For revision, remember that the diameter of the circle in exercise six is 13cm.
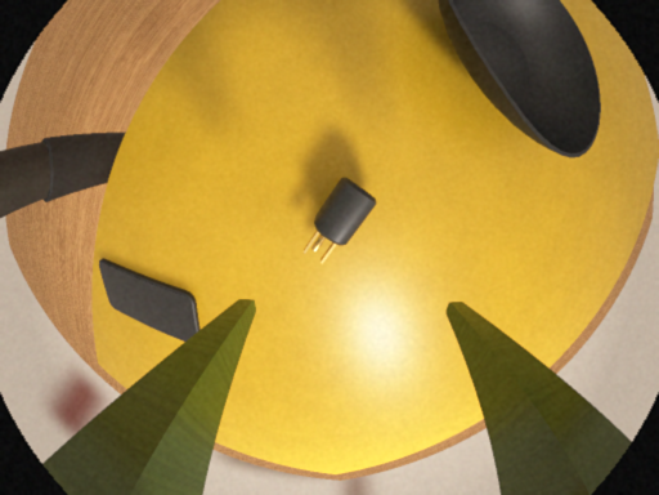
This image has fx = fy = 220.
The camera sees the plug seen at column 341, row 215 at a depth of 11.9cm.
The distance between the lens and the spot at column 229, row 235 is 16cm.
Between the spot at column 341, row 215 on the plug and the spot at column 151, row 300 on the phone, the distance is 21.4cm.
